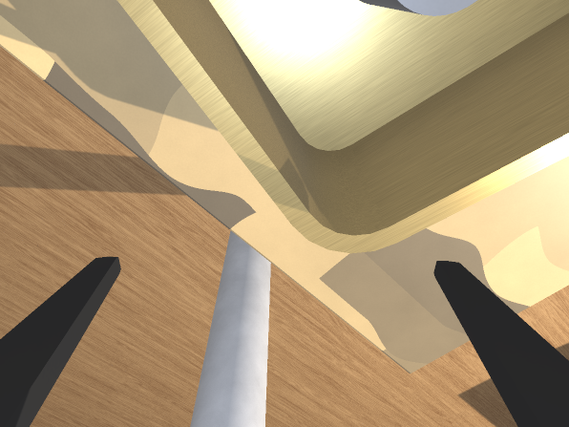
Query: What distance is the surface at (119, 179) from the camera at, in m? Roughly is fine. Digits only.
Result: 1.05
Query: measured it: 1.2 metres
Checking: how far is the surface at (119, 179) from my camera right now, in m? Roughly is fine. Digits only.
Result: 1.2
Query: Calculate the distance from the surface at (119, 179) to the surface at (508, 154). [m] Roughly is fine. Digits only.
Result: 1.21
